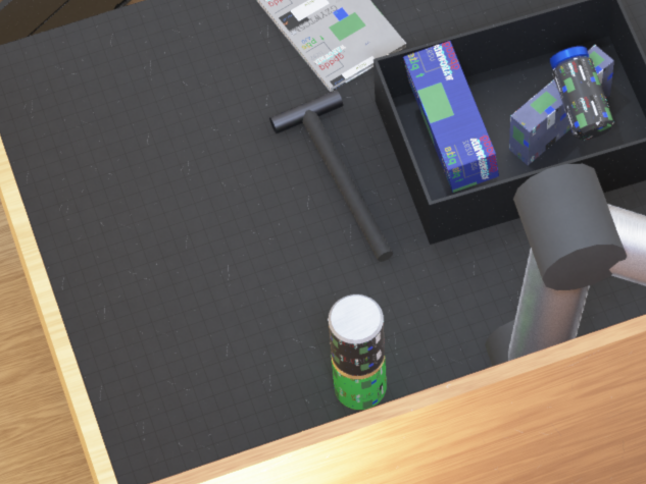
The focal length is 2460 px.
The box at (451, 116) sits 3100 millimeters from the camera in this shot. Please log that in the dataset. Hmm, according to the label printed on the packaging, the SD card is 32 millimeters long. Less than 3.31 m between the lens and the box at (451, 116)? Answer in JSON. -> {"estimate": true}
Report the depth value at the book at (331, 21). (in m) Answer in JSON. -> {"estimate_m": 3.32}
